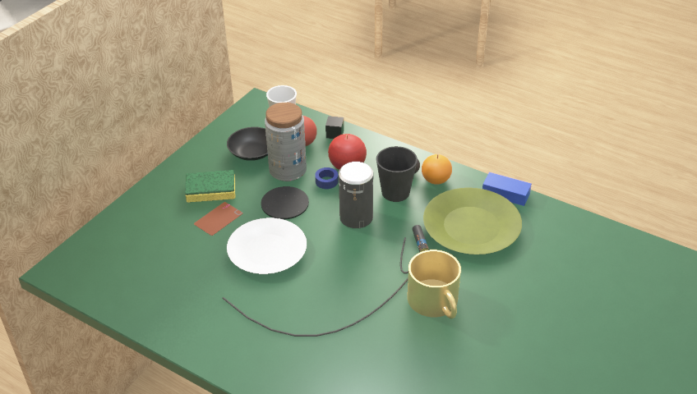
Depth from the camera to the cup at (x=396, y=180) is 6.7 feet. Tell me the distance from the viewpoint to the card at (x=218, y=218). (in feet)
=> 6.8 feet
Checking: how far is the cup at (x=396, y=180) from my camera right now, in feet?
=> 6.7 feet
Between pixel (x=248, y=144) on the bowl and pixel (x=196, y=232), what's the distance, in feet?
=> 1.1 feet
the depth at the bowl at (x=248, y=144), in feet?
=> 7.4 feet
